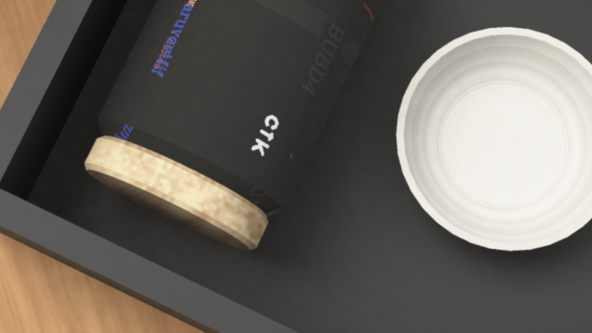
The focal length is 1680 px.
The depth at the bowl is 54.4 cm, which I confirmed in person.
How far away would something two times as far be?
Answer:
108.8 cm
